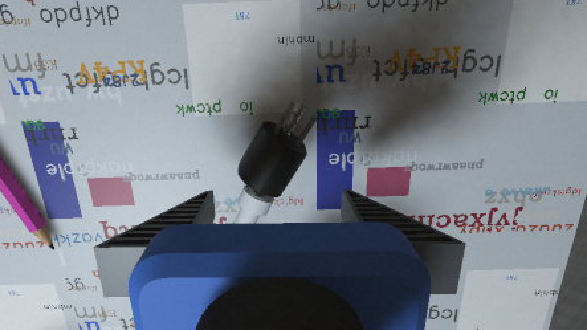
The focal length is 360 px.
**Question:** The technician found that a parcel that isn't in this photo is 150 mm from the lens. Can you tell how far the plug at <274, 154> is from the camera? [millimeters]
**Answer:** about 166 mm

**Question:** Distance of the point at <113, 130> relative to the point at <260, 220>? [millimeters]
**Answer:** about 99 mm

